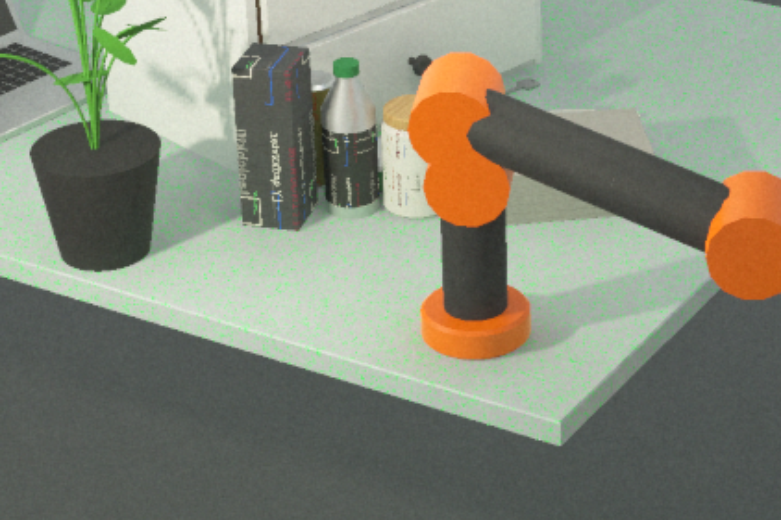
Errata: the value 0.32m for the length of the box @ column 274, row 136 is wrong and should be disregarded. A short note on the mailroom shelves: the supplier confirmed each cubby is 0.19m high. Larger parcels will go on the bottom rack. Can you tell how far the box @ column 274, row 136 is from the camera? Along the camera's viewing axis, the box @ column 274, row 136 is 2.8m out.
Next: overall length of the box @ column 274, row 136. The span of the box @ column 274, row 136 along its longest direction is 0.21m.
